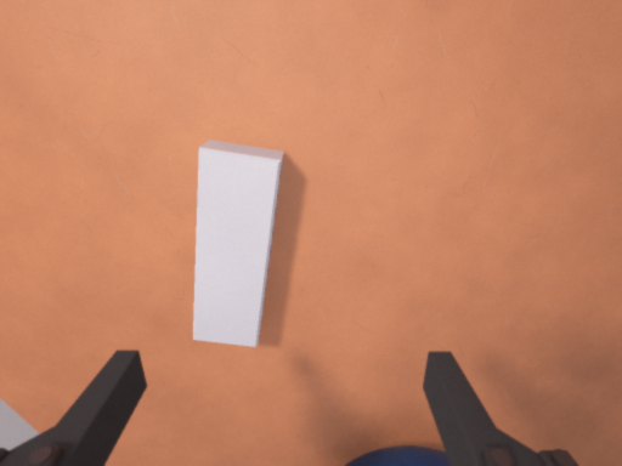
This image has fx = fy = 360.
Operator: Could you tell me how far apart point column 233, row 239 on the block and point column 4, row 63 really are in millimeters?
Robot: 142 mm.
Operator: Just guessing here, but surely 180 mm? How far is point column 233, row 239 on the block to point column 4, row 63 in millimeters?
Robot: 142 mm.
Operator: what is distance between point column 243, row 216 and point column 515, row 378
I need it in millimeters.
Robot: 239 mm.
